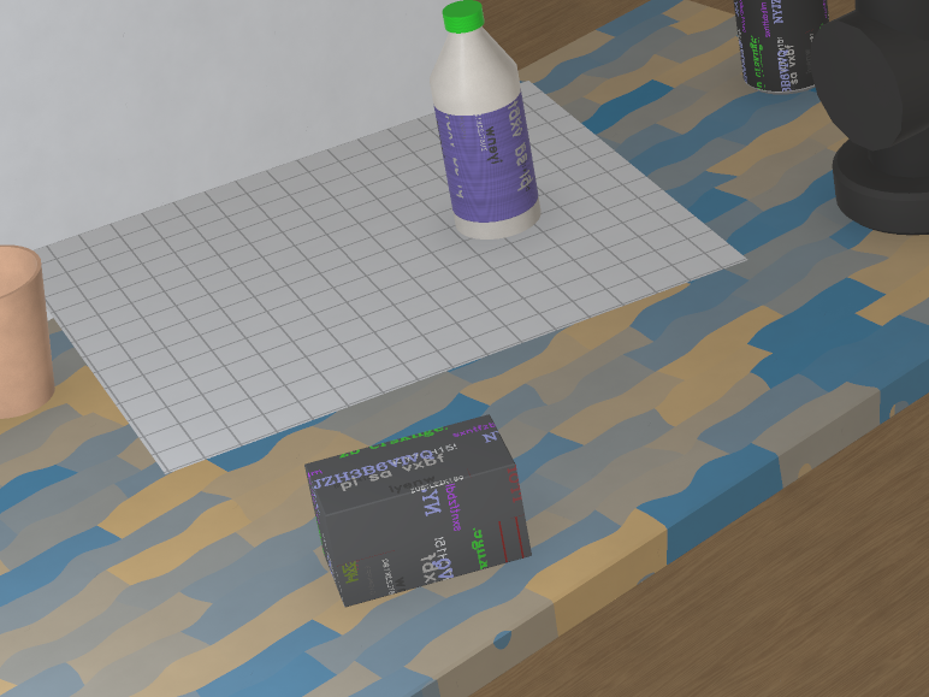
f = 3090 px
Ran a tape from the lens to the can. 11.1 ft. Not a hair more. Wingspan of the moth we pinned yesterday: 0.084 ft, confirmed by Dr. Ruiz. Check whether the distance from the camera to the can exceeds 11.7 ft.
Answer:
no
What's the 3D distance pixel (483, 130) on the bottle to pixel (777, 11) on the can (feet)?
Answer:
around 1.3 ft
